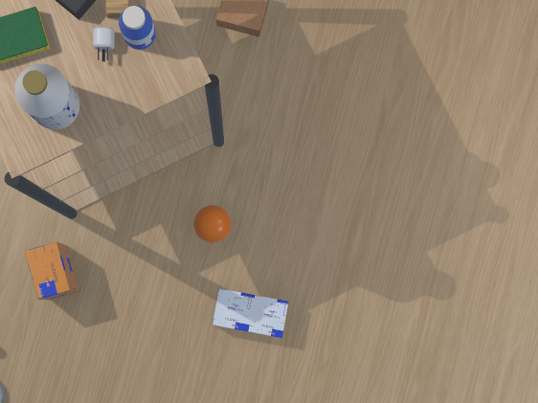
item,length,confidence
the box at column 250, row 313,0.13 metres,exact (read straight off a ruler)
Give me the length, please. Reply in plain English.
0.13 metres, as you mentioned.

